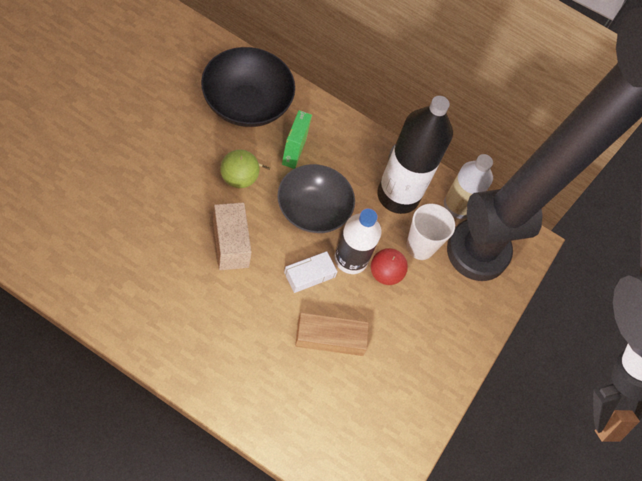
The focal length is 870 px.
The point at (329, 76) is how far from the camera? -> Approx. 7.6 feet.
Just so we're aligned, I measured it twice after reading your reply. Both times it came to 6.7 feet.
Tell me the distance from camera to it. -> 6.7 feet.
